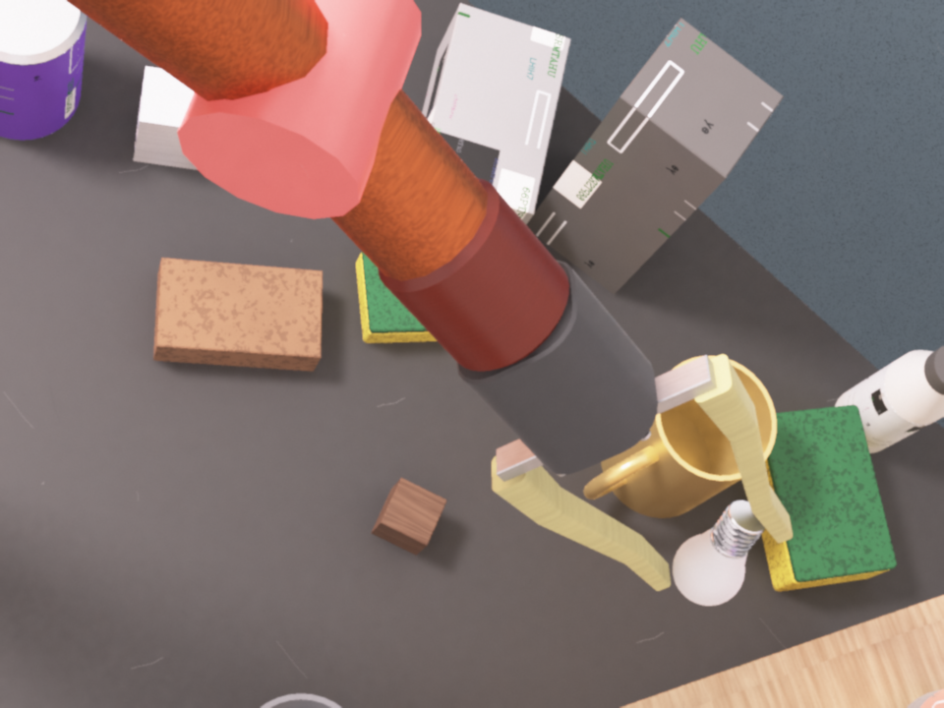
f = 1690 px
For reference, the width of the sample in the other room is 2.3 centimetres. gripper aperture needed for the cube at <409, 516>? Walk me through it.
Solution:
Distance from the camera ≈ 100.8 cm
Endpoints: (383, 504), (434, 529)
Apparent size = sqrt((434 - 383)^2 + (529 - 504)^2) = 57 px
Real size = distance from the camera * apparent size / focal length = 100.8 * 57 / 1690 = 3.4 cm
